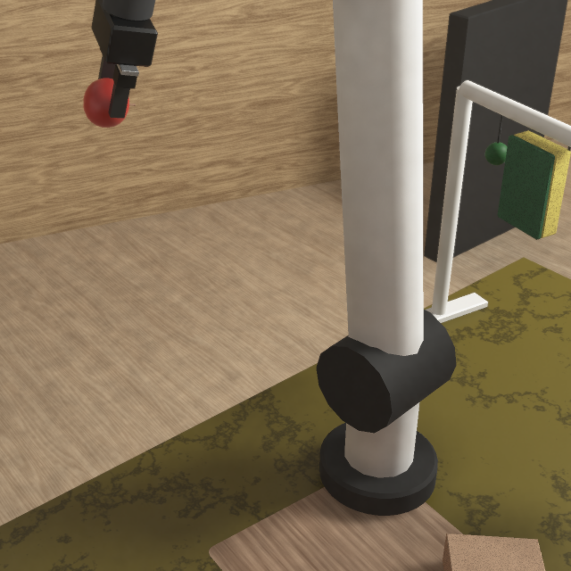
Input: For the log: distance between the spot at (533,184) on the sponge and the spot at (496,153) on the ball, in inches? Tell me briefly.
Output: Around 3.4 inches.
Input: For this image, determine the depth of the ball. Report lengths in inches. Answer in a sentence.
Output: The camera is 44.8 inches from the ball.
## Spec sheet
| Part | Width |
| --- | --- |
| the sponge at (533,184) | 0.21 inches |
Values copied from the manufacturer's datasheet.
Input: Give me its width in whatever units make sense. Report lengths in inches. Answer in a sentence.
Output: About 2.9 inches, going by the photo. Is 0.21 inches a typo?
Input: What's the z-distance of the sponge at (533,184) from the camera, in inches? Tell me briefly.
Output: 42 inches.
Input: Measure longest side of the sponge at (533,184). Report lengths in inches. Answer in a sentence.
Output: I'd put the sponge at (533,184) at 4.5 inches.
